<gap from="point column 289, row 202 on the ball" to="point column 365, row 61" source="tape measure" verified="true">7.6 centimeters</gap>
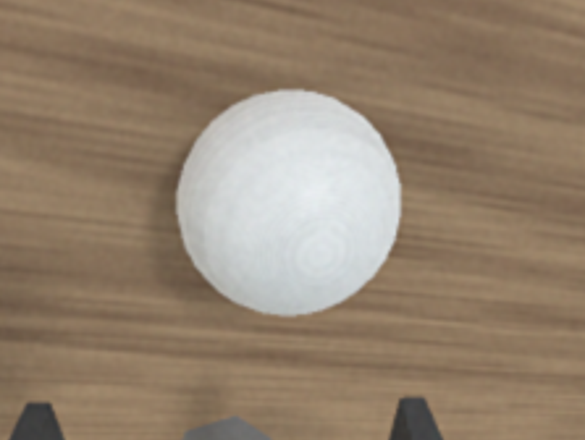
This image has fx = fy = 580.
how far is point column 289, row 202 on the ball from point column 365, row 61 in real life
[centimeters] 7.6
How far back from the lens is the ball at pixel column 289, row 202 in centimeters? 14
